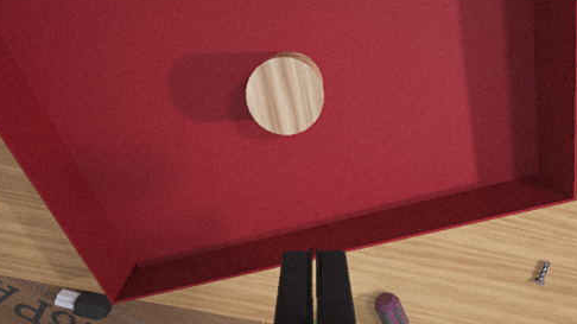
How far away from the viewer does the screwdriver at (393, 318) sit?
about 26 cm
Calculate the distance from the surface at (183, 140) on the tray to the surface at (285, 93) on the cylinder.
about 9.1 cm
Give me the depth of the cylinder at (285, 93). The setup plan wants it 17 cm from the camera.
about 18 cm
